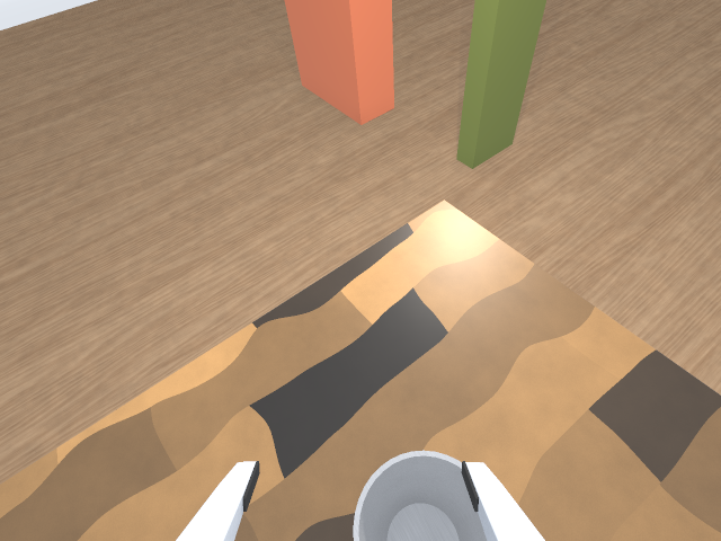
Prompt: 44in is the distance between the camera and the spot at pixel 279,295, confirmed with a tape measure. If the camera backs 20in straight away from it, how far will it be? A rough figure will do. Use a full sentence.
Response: It works out to 64in.

